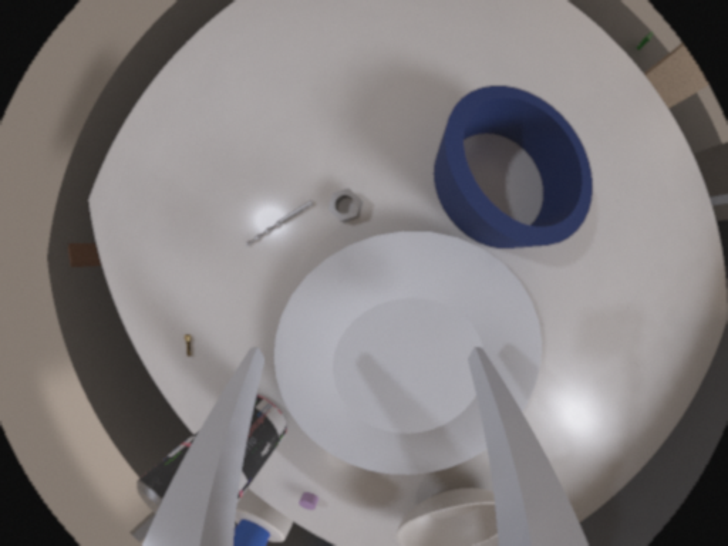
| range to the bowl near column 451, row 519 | 16 cm |
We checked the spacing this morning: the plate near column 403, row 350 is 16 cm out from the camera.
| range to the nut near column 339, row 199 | 16 cm |
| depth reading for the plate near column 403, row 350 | 16 cm |
